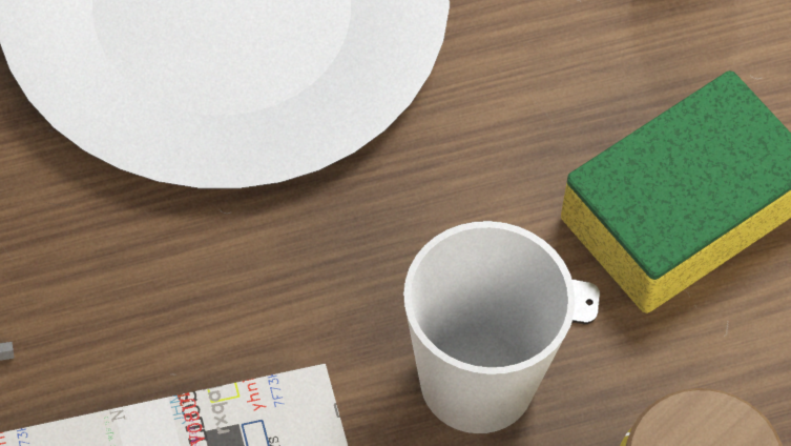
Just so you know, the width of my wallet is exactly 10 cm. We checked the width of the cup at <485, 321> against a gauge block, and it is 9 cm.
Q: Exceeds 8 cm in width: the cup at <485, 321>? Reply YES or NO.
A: YES
